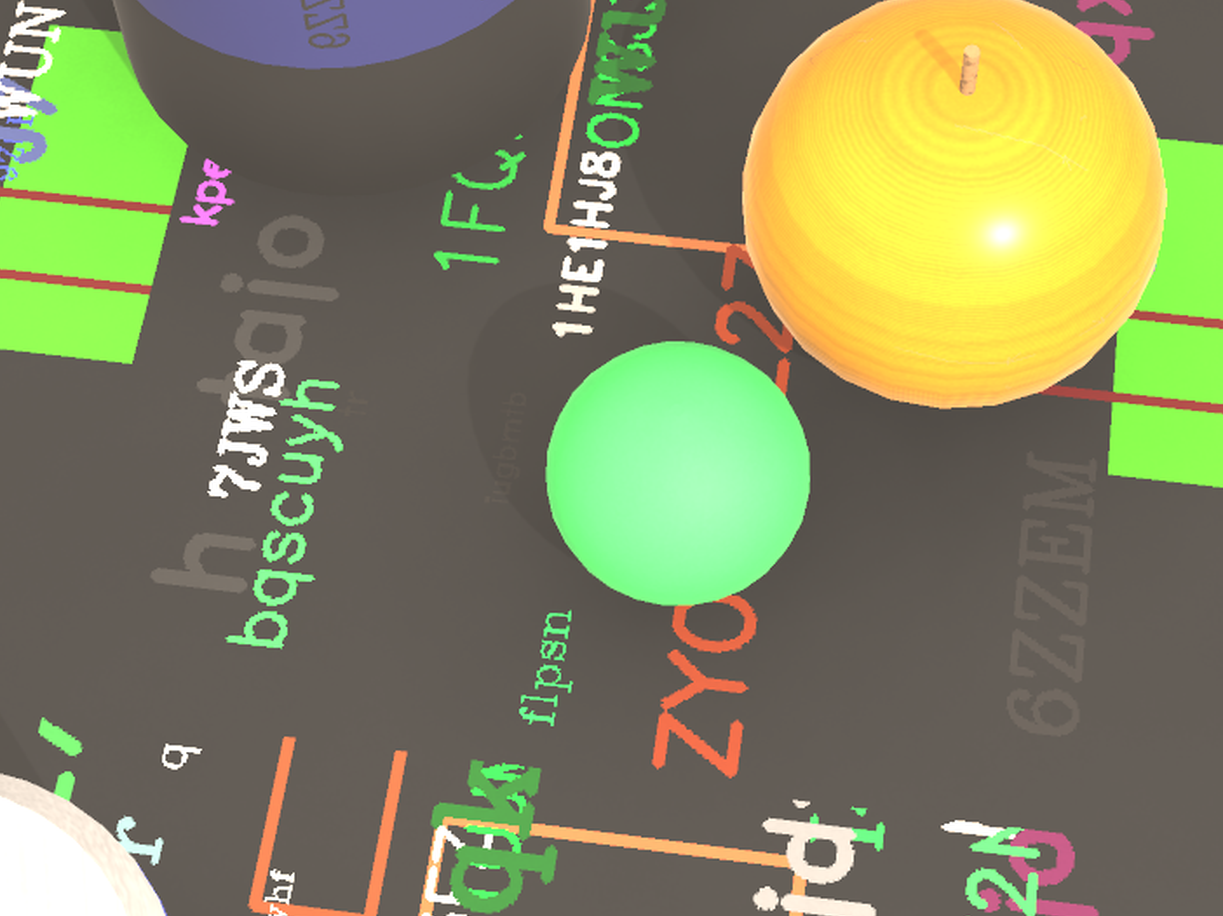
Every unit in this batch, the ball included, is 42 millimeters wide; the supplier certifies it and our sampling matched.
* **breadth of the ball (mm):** 42
